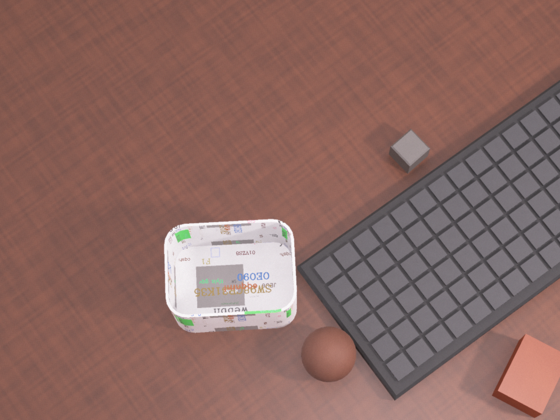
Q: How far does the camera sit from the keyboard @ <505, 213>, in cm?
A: 98.4
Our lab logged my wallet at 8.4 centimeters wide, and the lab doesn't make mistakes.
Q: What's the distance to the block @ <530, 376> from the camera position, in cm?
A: 93.2
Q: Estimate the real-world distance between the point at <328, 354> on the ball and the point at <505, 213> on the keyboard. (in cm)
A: 18.8
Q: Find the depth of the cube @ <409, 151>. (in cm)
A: 99
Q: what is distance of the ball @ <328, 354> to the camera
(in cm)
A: 92.7
